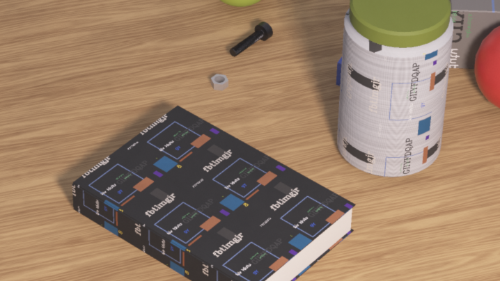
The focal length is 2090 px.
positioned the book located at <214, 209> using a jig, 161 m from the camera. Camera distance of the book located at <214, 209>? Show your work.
161 m can't be right, so I'll go by the picture.
Physical span ≈ 18.2 cm
Opposite edges: (118, 148), (311, 265)
Apparent span = √((311 - 118)² + (265 - 148)²) = 226 px
Depth = focal length · physical span / apparent span = 2090 · 18.2 / 226 = 168.3 cm
